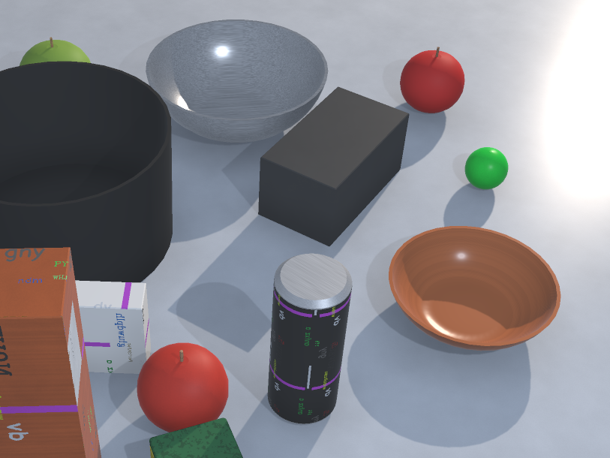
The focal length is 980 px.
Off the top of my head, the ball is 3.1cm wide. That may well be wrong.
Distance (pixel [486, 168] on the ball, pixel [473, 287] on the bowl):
13.4cm
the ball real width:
3.9cm
